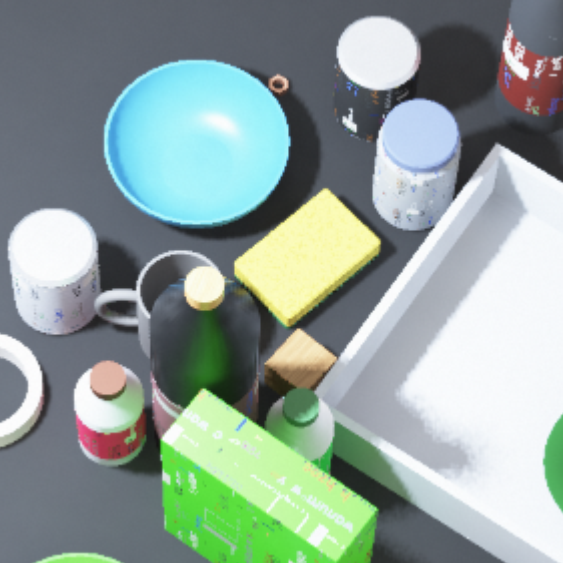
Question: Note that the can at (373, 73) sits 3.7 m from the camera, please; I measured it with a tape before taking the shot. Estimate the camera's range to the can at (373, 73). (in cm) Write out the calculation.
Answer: Distance from the camera = 370.0 cm (from the question)
So the depth is 370.0 cm.
